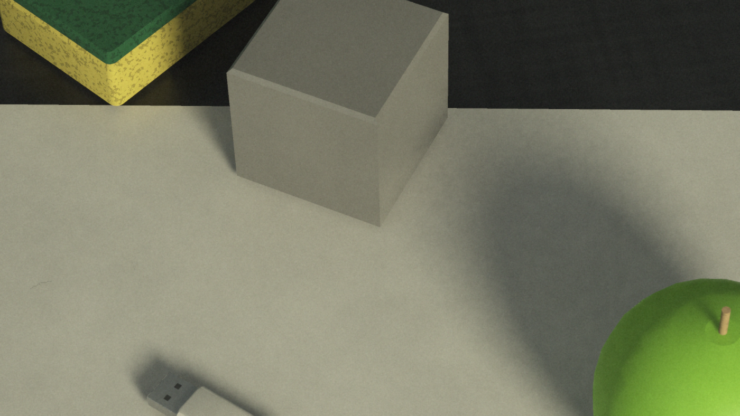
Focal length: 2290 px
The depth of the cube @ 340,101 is 72.3 cm.
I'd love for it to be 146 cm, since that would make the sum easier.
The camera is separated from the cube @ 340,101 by 72.3 cm.
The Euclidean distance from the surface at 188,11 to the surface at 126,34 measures 2.8 cm.
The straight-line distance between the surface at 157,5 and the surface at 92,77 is 3.4 cm.
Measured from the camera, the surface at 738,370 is 64.2 cm away.
